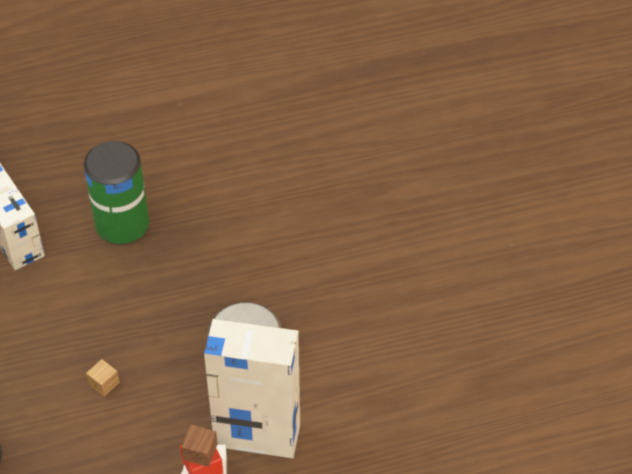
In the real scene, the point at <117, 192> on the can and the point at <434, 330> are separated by 40 centimetres, point to point.
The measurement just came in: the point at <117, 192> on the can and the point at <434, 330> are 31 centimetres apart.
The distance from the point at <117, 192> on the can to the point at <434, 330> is 31 centimetres.
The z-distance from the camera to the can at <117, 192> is 135 centimetres.
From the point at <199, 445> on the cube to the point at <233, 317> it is 18 centimetres.
